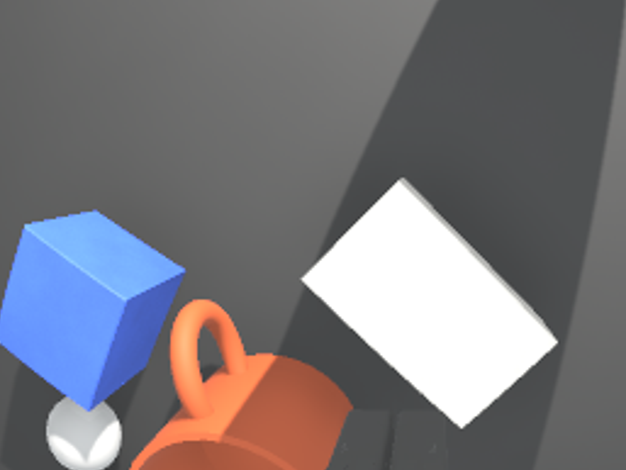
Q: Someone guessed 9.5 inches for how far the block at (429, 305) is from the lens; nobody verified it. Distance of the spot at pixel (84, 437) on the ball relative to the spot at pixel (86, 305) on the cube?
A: 3.1 inches
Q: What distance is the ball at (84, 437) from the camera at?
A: 9.3 inches
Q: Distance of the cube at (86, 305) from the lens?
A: 7.9 inches
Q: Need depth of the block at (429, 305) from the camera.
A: 7.6 inches
